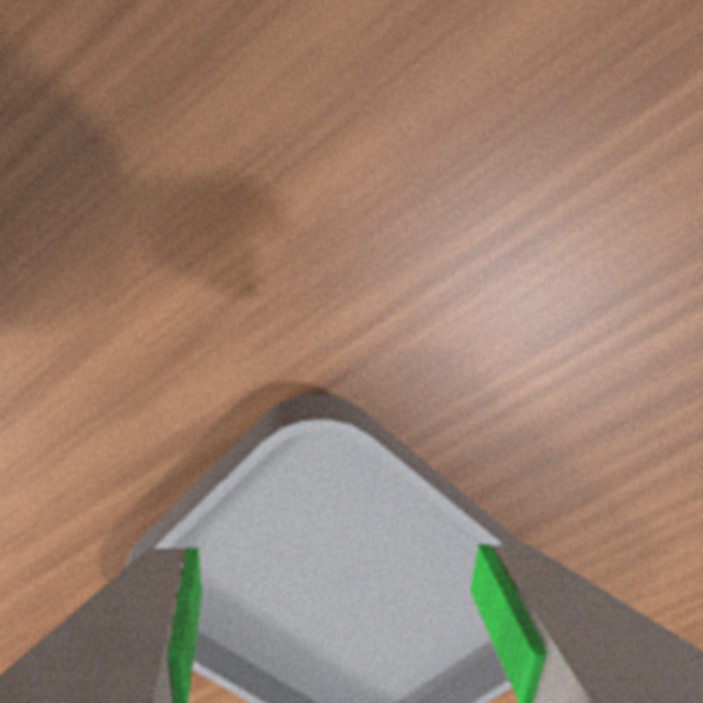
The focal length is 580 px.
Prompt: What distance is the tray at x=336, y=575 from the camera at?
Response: 22.1 centimetres

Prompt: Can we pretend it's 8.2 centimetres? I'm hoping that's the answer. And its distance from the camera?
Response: 22.1 centimetres

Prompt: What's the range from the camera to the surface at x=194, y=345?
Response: 18.1 centimetres

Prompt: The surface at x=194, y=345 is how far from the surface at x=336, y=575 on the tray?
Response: 10.8 centimetres

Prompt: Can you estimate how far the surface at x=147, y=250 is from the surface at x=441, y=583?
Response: 16.6 centimetres

